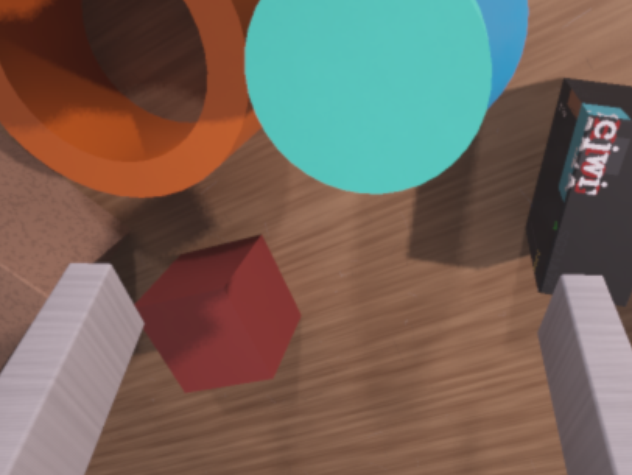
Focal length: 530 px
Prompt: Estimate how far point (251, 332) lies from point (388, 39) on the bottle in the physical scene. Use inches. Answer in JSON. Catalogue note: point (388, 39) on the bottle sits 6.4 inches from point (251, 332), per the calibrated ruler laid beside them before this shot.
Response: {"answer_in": 6.4}

